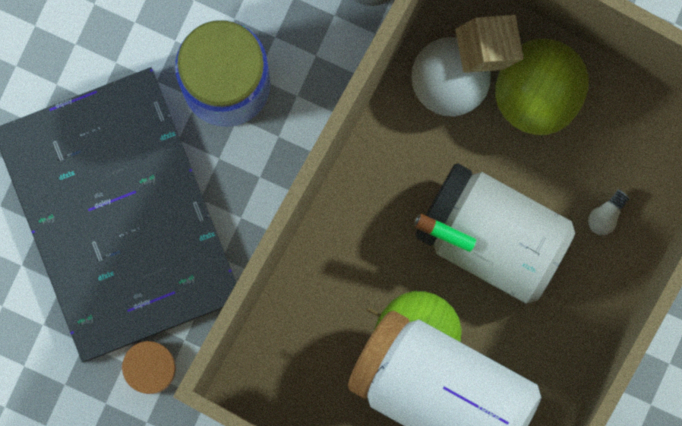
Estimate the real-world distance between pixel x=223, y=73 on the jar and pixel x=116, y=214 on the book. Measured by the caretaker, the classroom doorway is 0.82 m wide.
approximately 0.16 m
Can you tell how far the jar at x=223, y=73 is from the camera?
approximately 1.96 m
